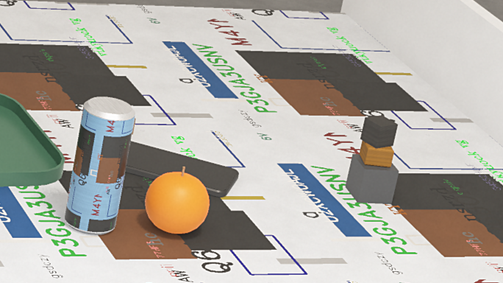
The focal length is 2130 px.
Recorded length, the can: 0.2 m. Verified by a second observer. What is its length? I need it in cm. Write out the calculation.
Actual span = 20.0 cm (your figure)
Answer: 20.0 cm
